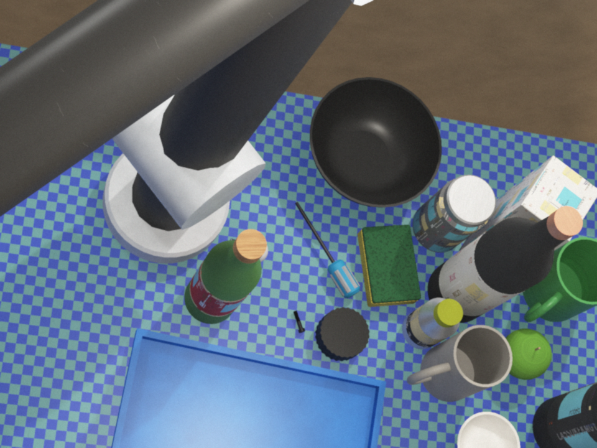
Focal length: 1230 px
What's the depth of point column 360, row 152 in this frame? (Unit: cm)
Approximately 149 cm.
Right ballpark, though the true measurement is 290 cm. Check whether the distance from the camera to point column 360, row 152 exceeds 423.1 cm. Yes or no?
no
